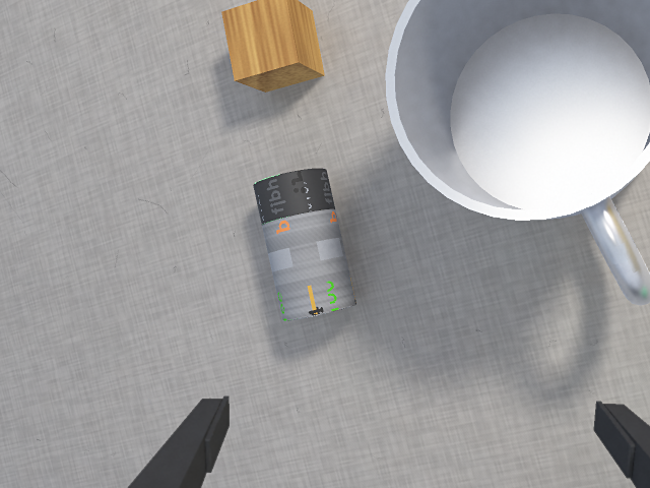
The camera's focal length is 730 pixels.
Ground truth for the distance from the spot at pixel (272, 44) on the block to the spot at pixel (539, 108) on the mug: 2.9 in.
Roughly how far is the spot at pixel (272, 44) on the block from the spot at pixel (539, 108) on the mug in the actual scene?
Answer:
Straight line: 2.9 in.
